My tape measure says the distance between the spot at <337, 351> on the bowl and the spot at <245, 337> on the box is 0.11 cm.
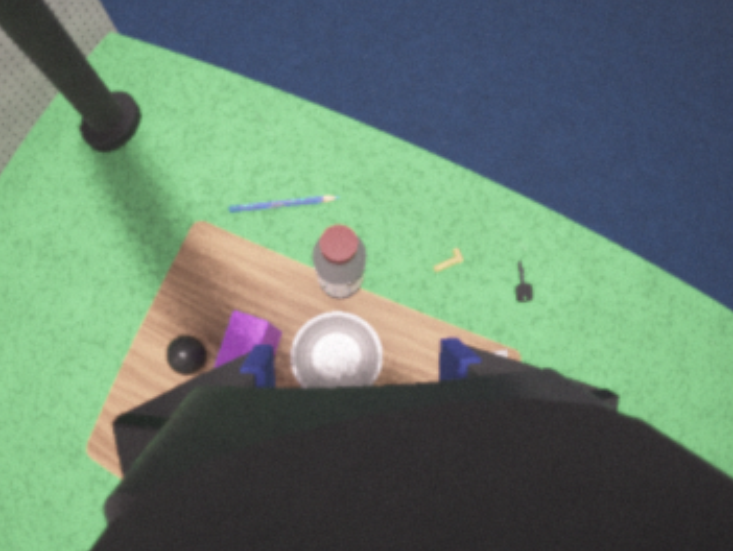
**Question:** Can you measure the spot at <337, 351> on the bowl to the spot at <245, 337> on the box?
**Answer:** About 0.114 meters, going by the photo. Is 0.11 cm a typo?

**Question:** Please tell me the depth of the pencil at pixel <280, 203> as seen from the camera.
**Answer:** 0.474 meters.

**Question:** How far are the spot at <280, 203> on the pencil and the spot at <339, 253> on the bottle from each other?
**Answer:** 0.163 meters.

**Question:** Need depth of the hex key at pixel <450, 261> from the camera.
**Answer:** 0.468 meters.

